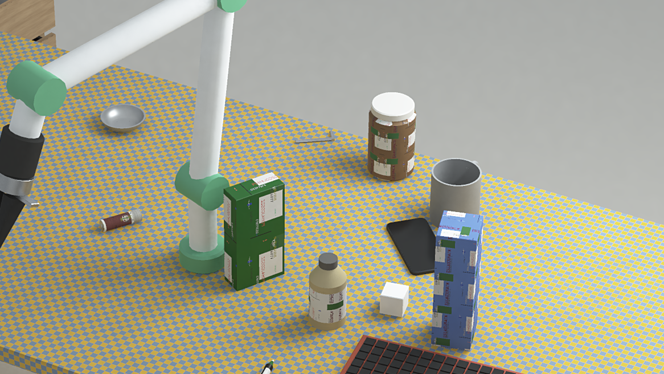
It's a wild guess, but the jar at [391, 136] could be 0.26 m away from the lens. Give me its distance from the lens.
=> roughly 4.15 m
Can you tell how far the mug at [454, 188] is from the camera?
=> roughly 4.04 m
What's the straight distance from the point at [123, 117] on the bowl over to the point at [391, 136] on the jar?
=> roughly 0.52 m
